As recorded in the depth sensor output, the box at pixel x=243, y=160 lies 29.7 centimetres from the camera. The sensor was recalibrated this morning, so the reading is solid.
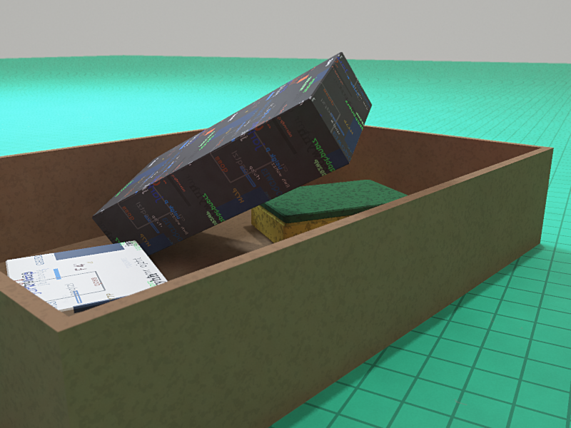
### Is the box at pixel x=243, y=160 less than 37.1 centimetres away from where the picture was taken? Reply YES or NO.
YES

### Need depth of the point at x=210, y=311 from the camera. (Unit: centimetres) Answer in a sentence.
The depth is 17.8 centimetres.

